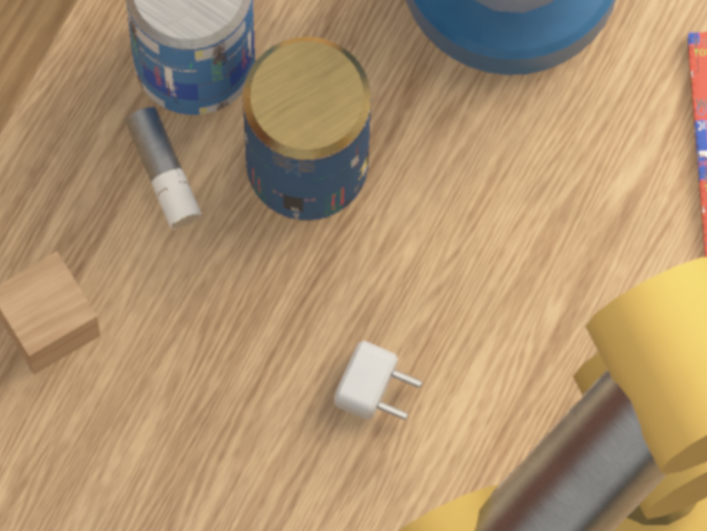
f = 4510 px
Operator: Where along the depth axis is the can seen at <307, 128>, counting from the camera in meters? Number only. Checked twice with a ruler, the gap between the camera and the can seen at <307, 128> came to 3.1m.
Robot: 3.1
